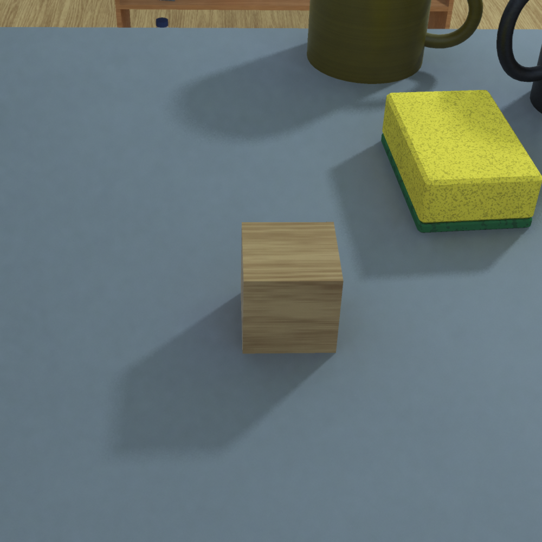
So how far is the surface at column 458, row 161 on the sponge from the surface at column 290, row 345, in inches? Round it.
6
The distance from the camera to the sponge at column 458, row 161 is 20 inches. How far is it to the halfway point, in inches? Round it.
10
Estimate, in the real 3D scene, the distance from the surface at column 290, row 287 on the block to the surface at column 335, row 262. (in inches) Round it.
1
